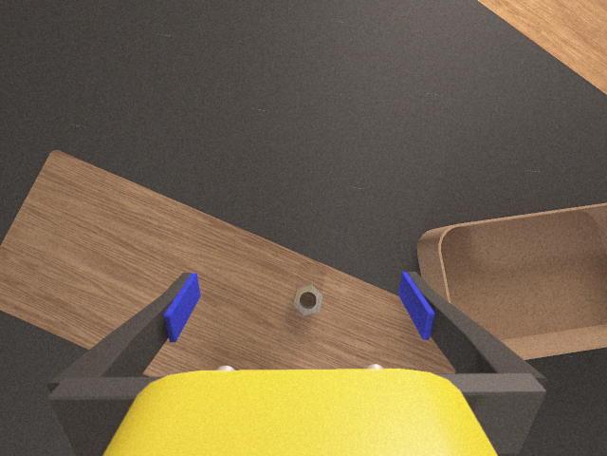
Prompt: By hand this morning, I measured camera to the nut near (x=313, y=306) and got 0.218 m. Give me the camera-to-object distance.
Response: 0.218 m

